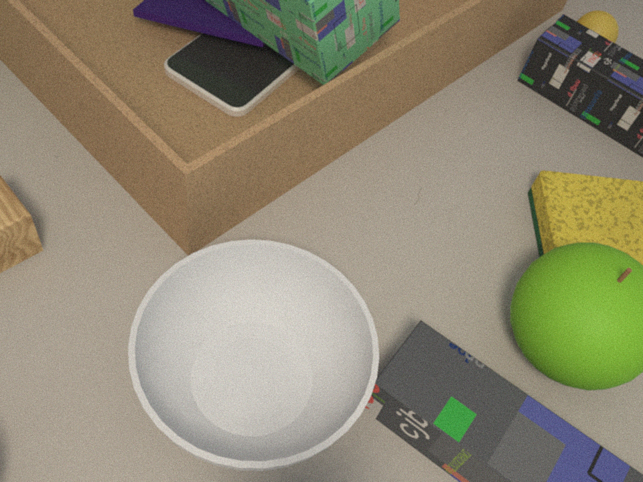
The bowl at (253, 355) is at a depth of 37.1cm.
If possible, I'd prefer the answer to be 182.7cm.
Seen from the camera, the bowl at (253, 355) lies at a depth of 37.1cm.
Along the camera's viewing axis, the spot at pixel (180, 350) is 35.9cm out.
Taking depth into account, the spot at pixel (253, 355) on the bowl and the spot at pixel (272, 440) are 4.9cm apart.
